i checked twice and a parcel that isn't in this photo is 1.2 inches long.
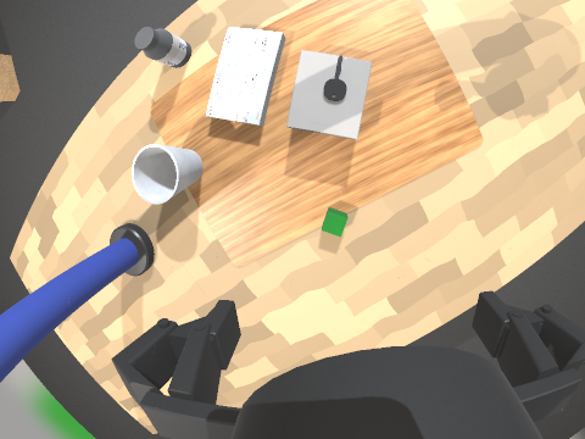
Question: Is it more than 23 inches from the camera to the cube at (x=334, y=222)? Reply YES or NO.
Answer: NO

